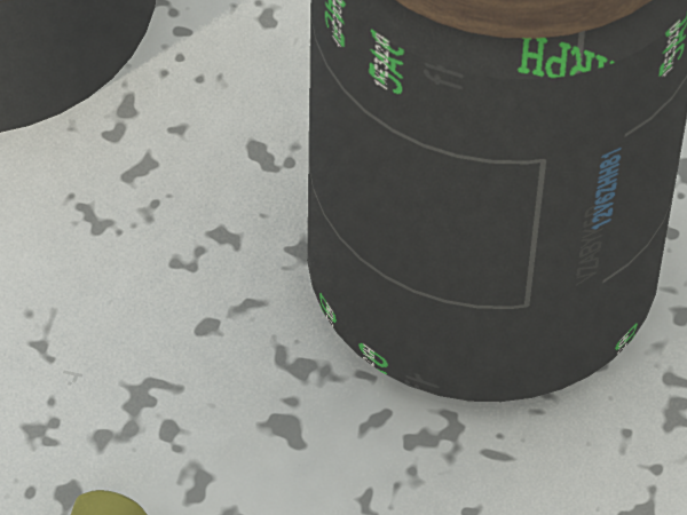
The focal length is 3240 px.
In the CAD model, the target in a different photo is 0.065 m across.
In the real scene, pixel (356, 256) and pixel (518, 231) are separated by 0.037 m, point to point.
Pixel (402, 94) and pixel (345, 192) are 0.04 m apart.
